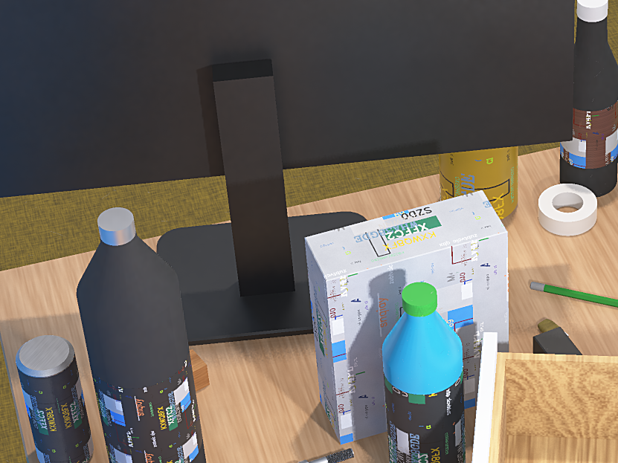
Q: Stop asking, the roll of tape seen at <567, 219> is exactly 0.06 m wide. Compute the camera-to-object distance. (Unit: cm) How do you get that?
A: Real size = 6.0 cm (given)
Edge pixels: (538, 209), (596, 209)
Apparent size = 596 - 538 = 58 px
Focal length ~ 2160 px
Distance from the camera = focal length * real size / apparent size = 2160 * 6.0 / 58 = 223.4 cm
